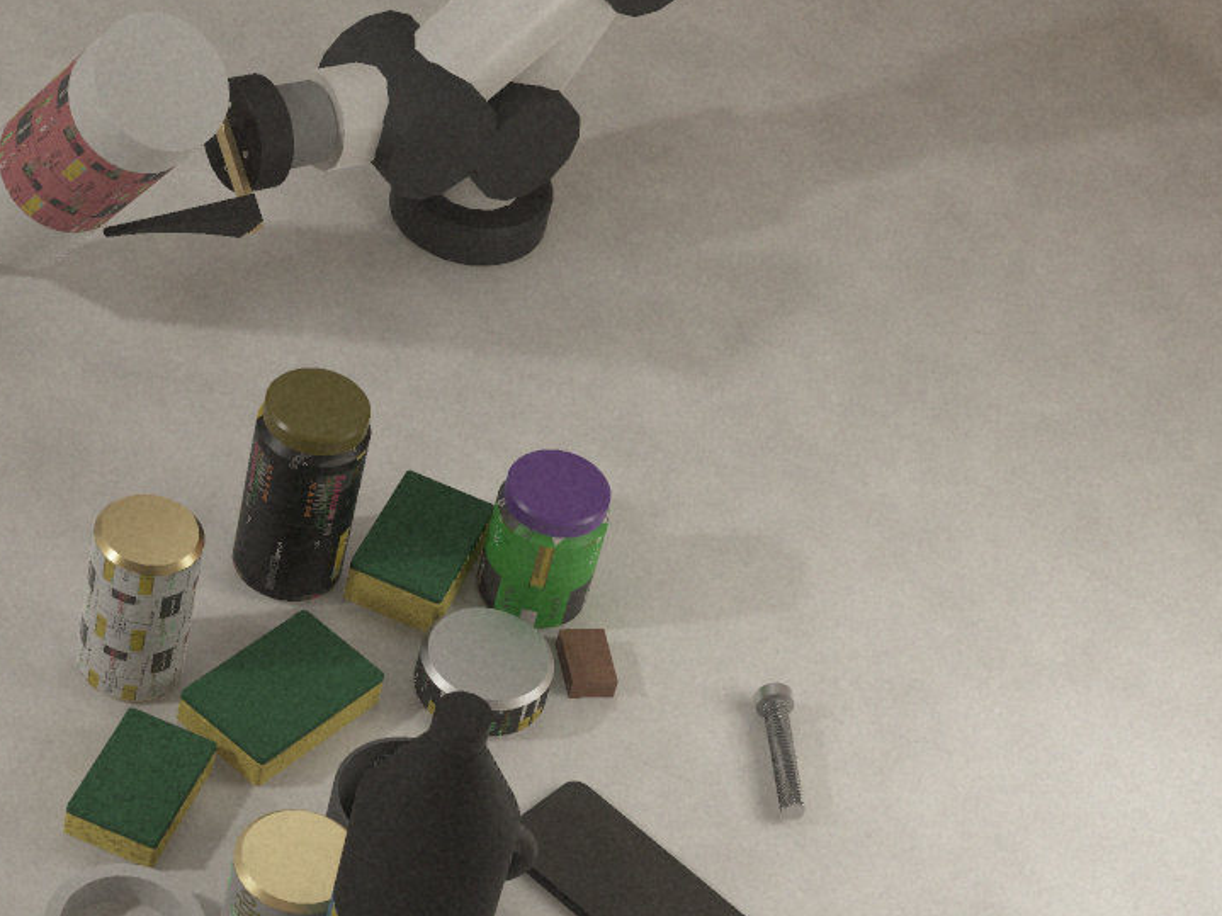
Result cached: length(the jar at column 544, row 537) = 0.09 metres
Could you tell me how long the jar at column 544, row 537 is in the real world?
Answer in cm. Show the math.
True size = 9.0 cm (from the question)
Answer: 9.0 cm
